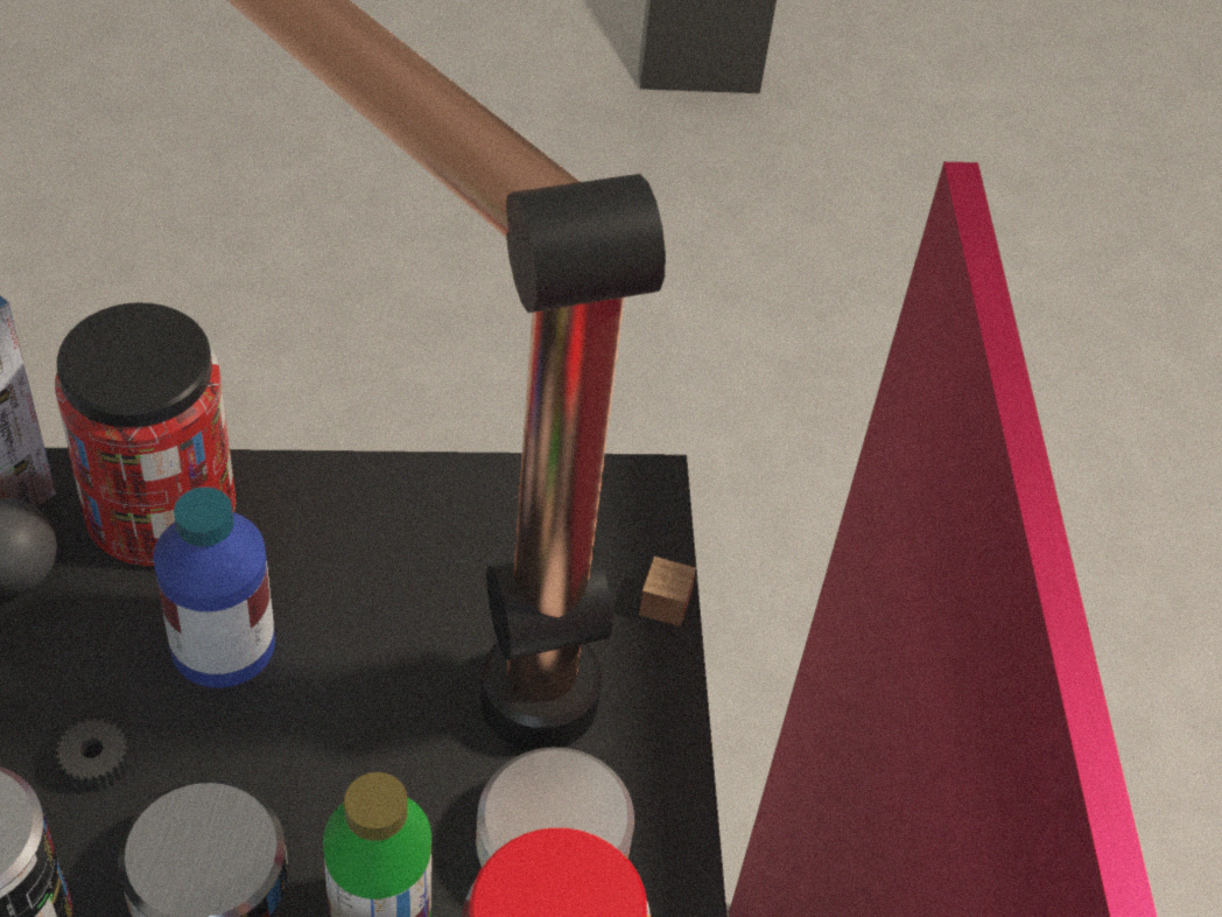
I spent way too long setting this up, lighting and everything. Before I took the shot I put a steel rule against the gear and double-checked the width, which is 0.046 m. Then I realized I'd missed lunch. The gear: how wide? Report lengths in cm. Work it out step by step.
Real size ≈ 4.6 cm (given)
So the width is 4.6 cm.
